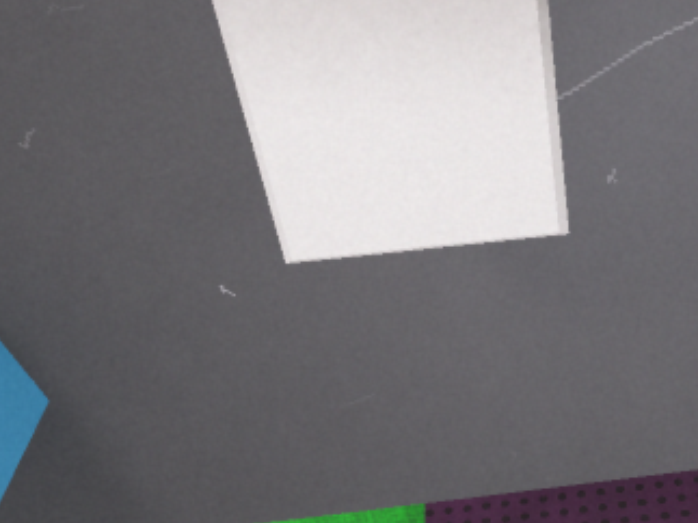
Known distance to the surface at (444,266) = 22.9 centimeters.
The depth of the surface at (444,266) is 22.9 centimeters.
